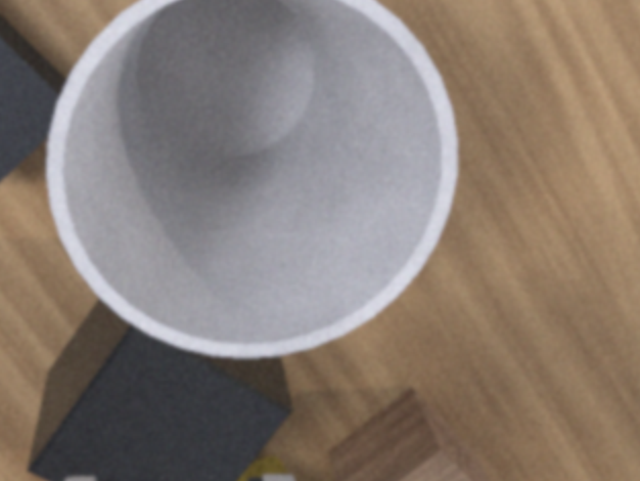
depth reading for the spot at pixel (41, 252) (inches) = 11.3
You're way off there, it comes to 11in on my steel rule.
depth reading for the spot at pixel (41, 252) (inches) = 11
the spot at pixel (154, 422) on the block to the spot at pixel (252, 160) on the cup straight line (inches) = 3
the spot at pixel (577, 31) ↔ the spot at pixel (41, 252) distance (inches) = 6.4
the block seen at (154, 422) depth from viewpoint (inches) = 9.7
